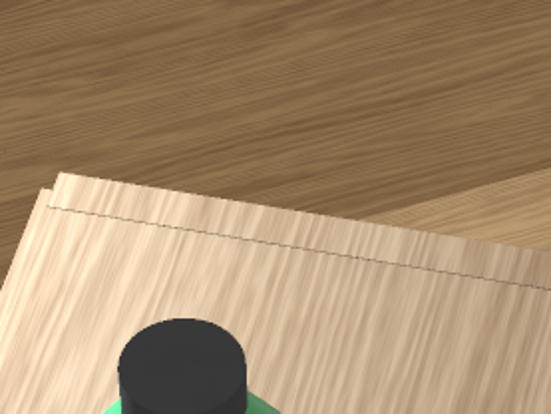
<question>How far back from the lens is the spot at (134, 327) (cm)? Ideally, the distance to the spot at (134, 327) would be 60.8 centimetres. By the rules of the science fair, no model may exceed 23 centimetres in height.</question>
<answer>about 107.5 centimetres</answer>
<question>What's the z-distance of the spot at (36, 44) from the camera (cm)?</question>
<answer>about 292.7 centimetres</answer>
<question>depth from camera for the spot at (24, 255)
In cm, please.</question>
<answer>about 109.4 centimetres</answer>
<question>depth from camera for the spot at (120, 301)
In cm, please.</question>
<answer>about 108.2 centimetres</answer>
